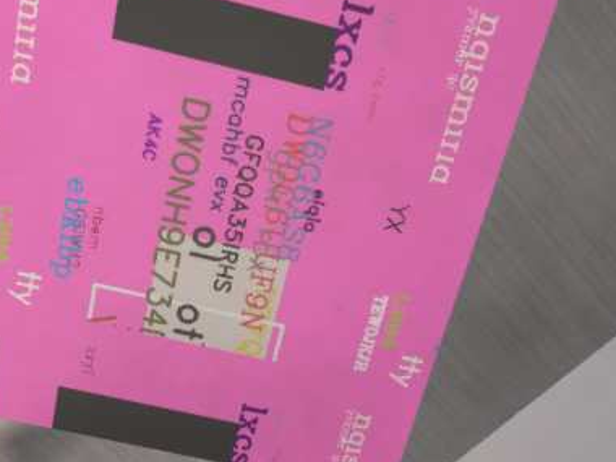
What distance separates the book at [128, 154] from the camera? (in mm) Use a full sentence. Relative to the camera, the book at [128, 154] sits at a depth of 96 mm.
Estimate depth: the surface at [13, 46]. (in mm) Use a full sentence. The camera depth at the surface at [13, 46] is 91 mm.
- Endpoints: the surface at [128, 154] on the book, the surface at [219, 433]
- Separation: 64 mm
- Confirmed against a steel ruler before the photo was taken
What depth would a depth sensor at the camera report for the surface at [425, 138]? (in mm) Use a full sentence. The z-distance from the camera to the surface at [425, 138] is 108 mm.
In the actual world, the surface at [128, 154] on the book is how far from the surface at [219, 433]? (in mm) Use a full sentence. Taking depth into account, the surface at [128, 154] on the book and the surface at [219, 433] are 64 mm apart.
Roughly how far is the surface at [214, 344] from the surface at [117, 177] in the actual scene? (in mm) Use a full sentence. From the surface at [214, 344] to the surface at [117, 177] it is 40 mm.
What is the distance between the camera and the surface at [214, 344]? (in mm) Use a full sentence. The surface at [214, 344] sits 108 mm from the camera.
